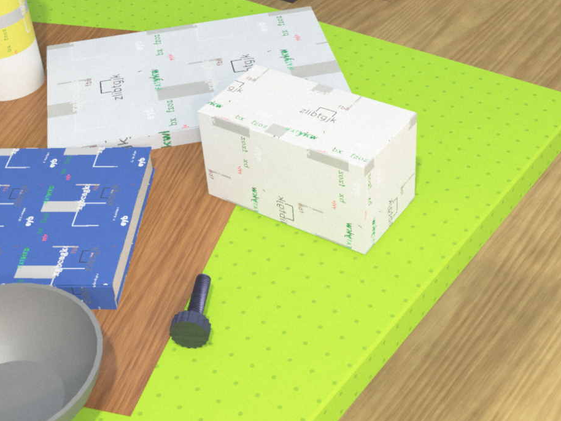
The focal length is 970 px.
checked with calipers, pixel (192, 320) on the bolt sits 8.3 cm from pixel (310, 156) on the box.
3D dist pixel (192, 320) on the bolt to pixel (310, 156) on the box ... 8.3 cm
